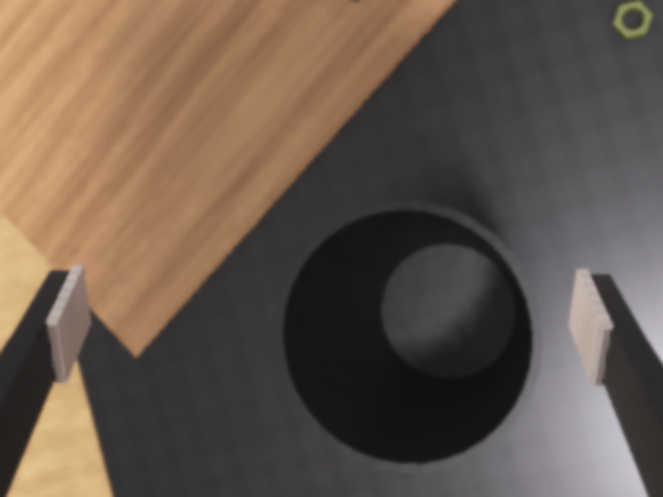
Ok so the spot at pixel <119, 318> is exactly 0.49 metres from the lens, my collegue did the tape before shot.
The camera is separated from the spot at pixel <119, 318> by 0.49 metres.
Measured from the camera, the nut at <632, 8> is 0.417 metres away.
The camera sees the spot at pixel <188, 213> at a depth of 0.479 metres.
